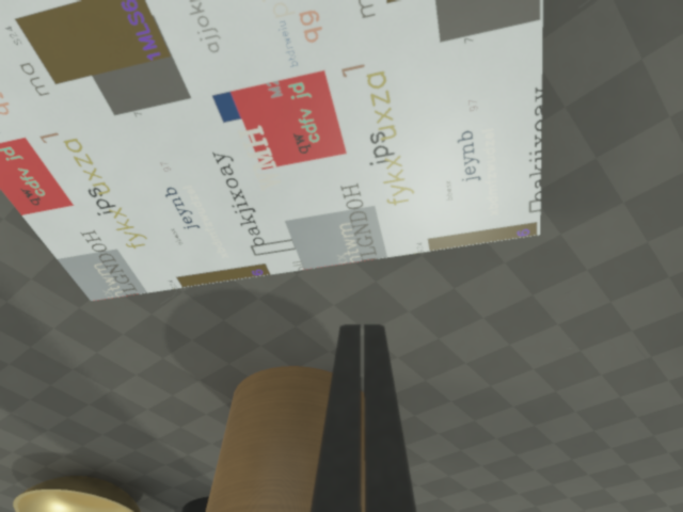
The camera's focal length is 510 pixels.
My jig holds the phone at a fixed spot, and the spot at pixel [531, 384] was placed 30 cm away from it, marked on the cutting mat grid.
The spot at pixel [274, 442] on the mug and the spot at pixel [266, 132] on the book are 16.4 cm apart.
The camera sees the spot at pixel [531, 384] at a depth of 30 cm.
